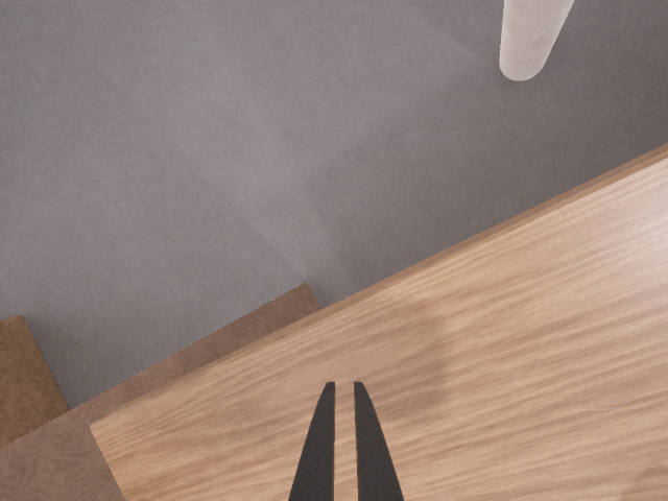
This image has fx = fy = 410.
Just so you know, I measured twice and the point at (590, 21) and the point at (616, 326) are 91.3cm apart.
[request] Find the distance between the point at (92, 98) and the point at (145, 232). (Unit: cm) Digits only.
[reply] 44.3
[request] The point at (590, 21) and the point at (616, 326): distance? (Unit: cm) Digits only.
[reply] 91.3
